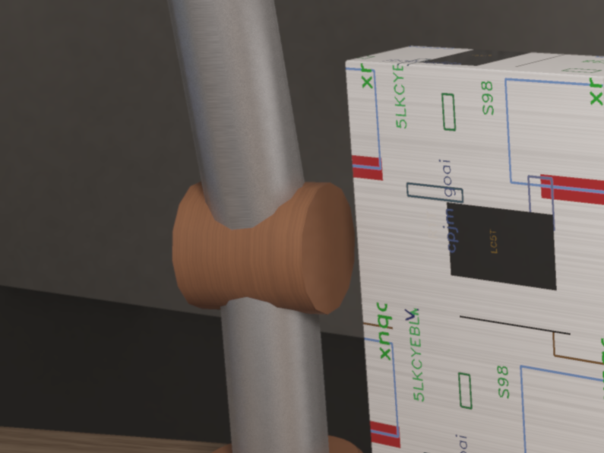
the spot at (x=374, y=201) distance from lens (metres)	1.32
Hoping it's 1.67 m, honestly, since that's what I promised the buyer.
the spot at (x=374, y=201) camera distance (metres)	1.32
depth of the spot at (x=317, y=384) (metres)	1.38
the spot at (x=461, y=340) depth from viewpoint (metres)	1.3
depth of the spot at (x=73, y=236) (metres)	4.69
